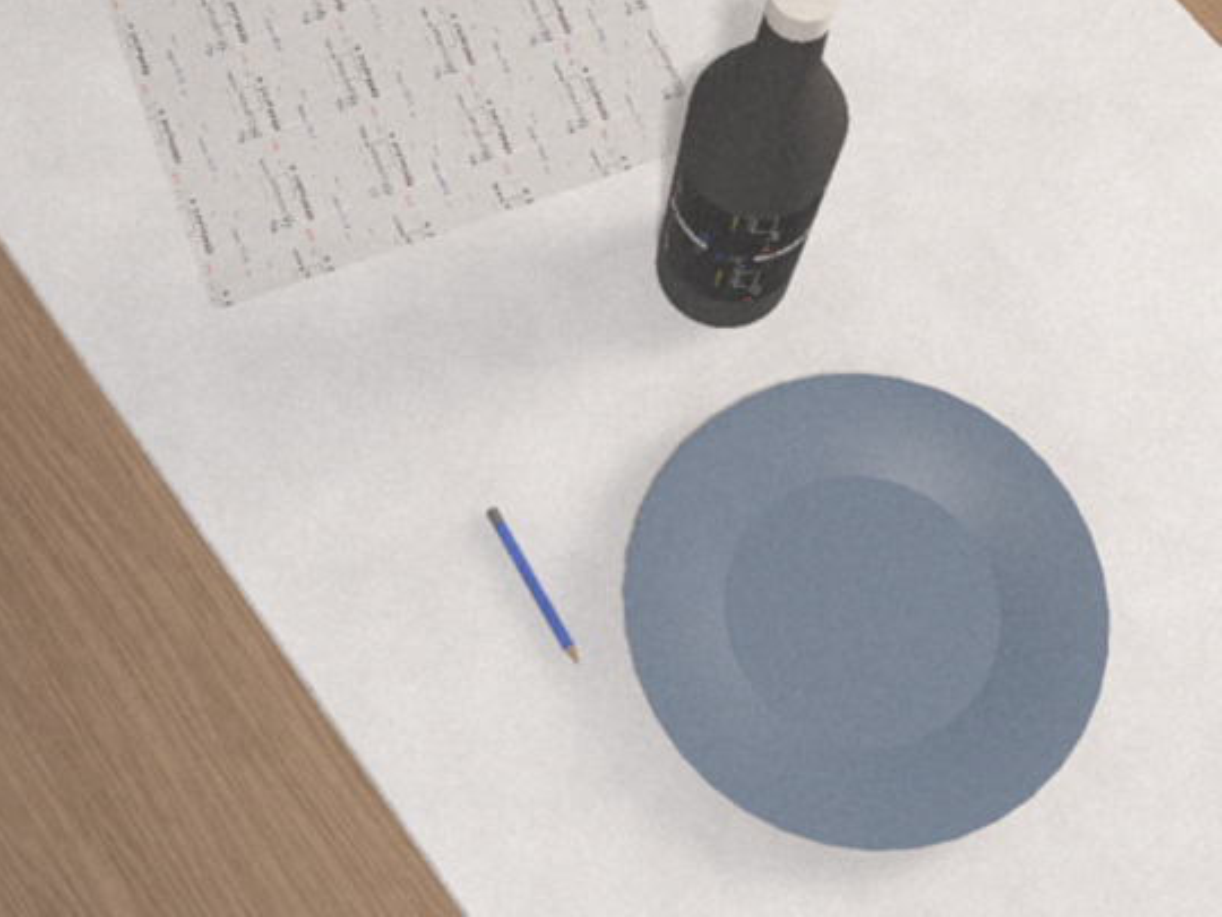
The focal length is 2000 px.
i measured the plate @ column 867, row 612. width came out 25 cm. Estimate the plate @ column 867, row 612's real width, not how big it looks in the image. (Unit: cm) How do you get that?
Actual size = 25.0 cm (given)
No estimate is needed, so the answer is 25.0 cm.
